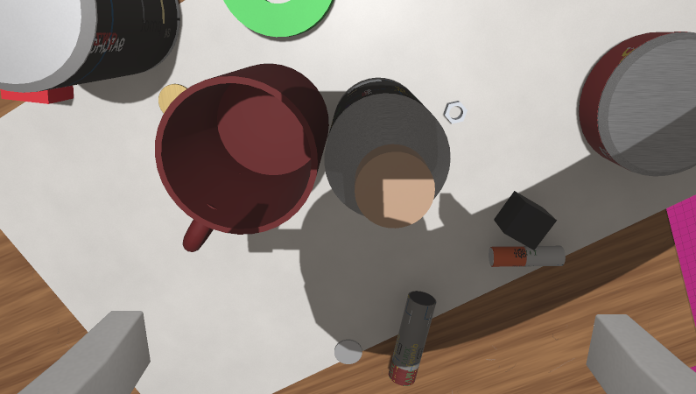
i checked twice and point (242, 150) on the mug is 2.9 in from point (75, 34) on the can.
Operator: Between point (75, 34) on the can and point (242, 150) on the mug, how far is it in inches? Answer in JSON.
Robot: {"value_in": 2.9}
